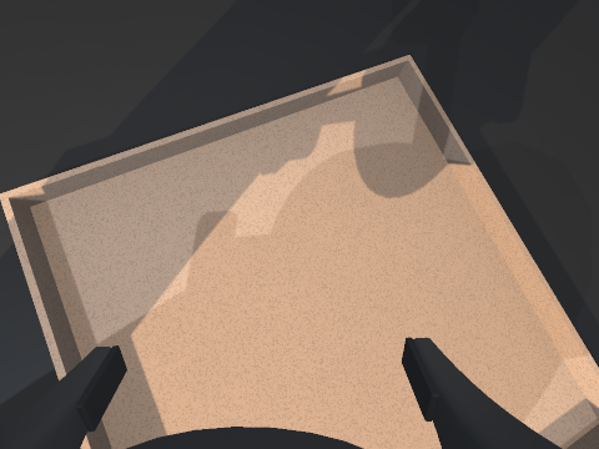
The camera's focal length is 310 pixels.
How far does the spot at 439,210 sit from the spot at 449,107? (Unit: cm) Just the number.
8.4
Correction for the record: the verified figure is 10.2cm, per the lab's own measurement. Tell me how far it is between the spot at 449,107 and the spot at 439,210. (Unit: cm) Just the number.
10.2
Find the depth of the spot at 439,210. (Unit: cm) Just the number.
26
